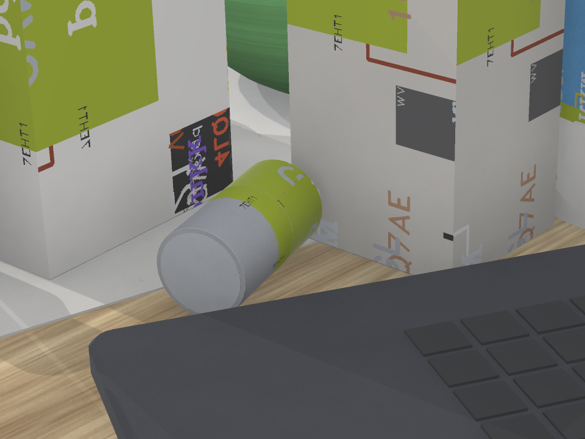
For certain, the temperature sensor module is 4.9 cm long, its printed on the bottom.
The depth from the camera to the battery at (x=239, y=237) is 50.3 cm.
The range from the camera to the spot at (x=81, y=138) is 53.5 cm.
